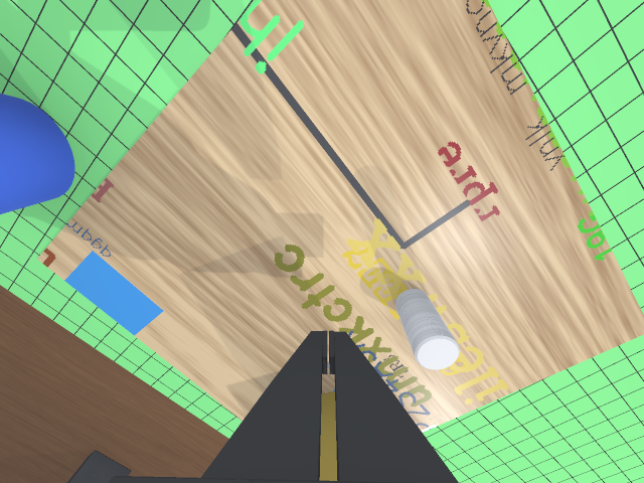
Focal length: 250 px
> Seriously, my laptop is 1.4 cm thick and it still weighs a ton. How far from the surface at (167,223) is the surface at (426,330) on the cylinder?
It comes to 14.6 cm.
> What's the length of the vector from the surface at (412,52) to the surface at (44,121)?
I get 17.3 cm.
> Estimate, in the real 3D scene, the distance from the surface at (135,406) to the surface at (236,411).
My estimate is 155.5 cm.
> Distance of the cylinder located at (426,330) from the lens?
Approximately 11.6 cm.
